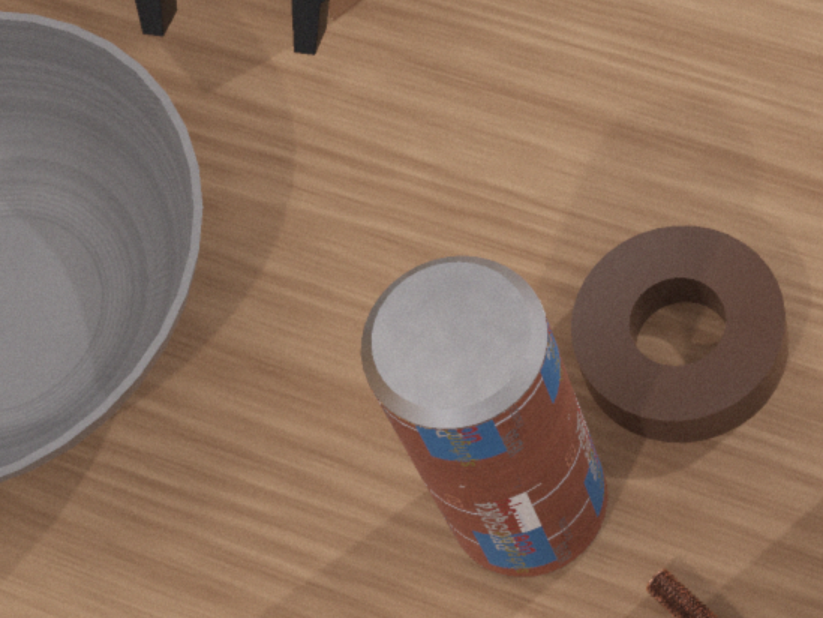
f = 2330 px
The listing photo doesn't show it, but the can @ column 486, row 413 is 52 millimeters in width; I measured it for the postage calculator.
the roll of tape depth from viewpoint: 773 millimeters
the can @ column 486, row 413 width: 52 millimeters
